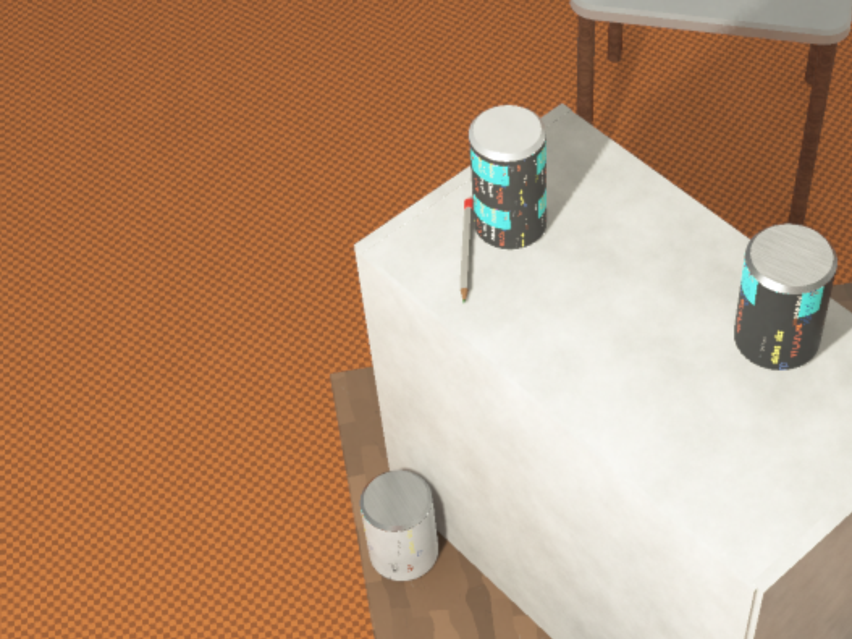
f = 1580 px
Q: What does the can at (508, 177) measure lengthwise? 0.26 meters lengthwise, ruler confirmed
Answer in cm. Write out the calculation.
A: Actual span = 26.0 cm (your figure)
No estimate is needed, so the answer is 26.0 cm.
